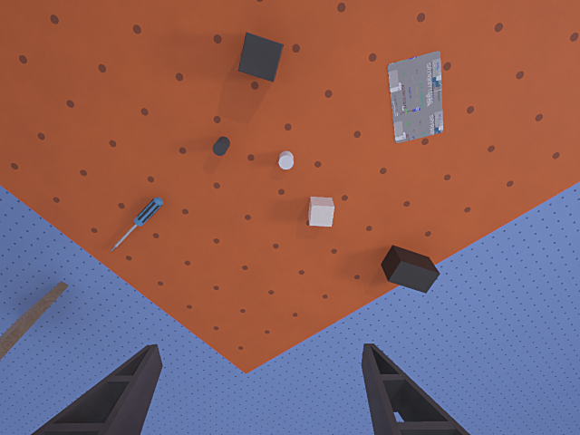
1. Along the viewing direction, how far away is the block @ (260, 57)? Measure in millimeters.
298 mm.
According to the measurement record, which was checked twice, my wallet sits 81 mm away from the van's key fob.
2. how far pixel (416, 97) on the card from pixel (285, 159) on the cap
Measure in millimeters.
157 mm.
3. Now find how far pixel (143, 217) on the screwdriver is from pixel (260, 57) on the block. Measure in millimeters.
240 mm.
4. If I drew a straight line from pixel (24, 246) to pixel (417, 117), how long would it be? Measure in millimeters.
1509 mm.
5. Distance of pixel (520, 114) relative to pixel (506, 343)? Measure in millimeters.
1562 mm.
